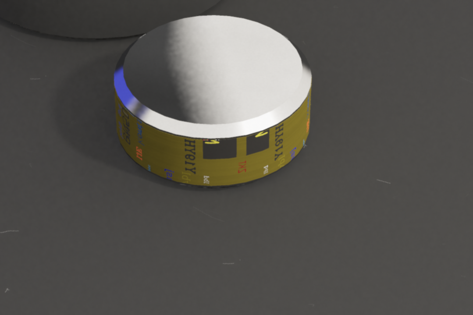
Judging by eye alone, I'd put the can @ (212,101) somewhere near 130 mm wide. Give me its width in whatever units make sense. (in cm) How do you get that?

Depth ≈ 68.5 cm
Endpoints: (115, 101), (310, 101)
Size in pixels = 310 − 115 = 195 px
Focal length ≈ 1610 px
Real size = depth × size in pixels ÷ focal length = 68.5 × 195 ÷ 1610 = 8.3 cm
